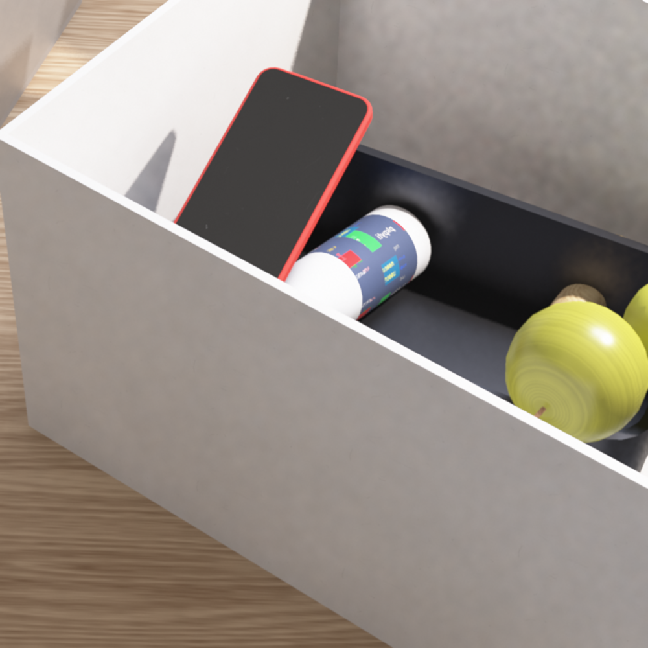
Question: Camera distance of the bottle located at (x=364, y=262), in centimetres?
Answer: around 108.2 cm

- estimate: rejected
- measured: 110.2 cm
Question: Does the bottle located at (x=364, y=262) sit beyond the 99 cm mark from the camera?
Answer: yes

